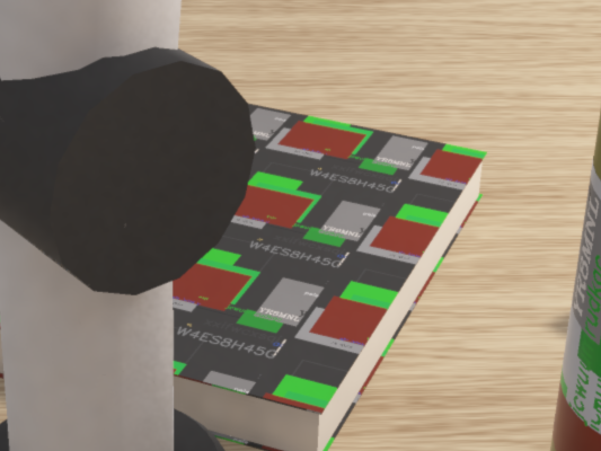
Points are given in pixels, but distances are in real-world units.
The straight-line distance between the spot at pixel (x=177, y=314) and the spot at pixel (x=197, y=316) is 9 mm.
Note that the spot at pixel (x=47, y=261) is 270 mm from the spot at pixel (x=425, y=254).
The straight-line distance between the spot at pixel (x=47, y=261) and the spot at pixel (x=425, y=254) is 270 mm.
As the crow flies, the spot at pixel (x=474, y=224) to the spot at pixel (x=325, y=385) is 190 mm.
